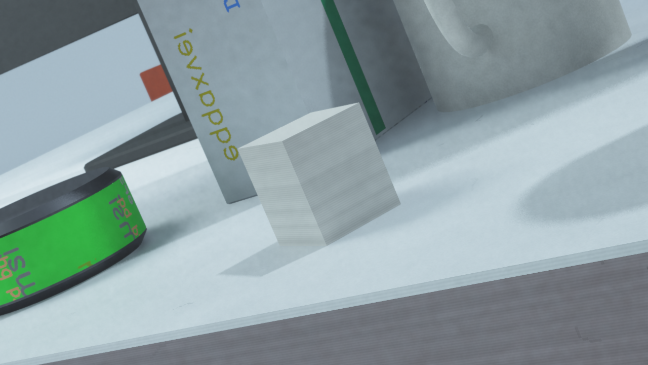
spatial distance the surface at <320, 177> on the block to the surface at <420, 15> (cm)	15.7
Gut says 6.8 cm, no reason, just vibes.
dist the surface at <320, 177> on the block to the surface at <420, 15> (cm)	15.7
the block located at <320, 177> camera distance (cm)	35.5
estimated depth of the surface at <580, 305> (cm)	25.4
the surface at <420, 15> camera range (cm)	49
